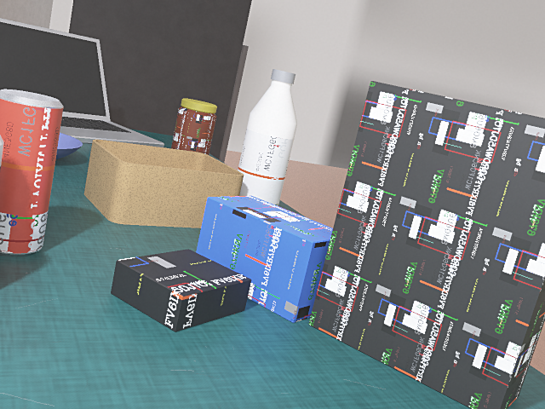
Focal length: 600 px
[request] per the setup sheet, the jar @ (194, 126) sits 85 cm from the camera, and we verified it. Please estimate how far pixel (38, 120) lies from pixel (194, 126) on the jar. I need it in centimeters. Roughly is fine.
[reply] 48
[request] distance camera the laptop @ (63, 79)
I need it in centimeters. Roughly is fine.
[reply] 98
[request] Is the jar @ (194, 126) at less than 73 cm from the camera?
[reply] no
